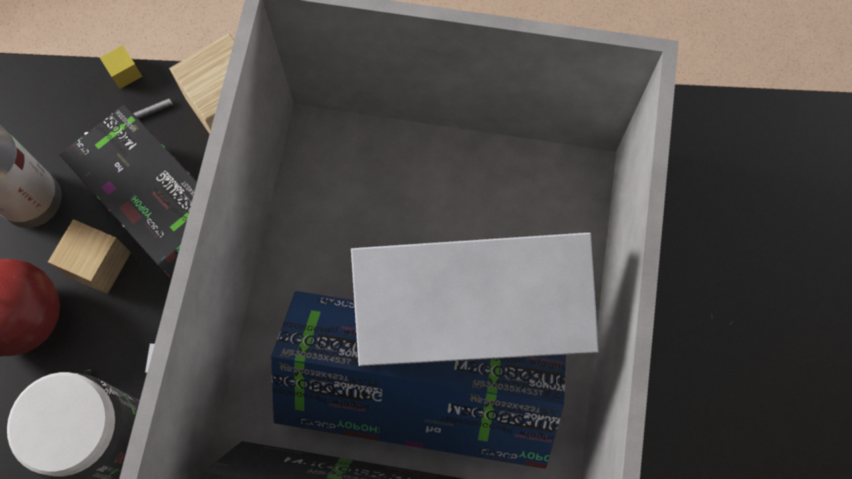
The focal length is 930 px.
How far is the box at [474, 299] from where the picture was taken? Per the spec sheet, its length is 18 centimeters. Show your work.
Physical size ≈ 18.0 cm, as given
Edge pixels: (355, 308), (594, 292)
Size in the image = √((594 − 355)² + (308 − 292)²) = 240 px
Distance = focal length × physical size / size in the image = 930 × 18.0 / 240 = 69.8 cm
